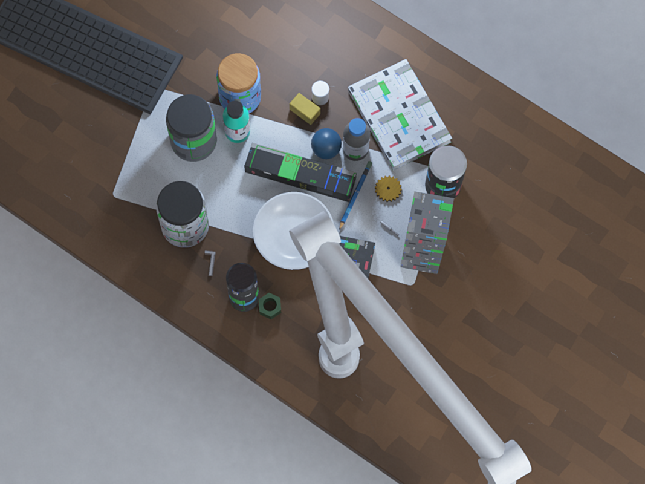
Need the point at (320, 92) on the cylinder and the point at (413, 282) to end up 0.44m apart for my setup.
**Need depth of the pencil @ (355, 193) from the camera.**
2.92m

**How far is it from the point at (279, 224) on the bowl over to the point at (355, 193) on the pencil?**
0.15m

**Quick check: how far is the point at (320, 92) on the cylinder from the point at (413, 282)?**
0.39m

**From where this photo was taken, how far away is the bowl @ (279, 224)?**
2.9m

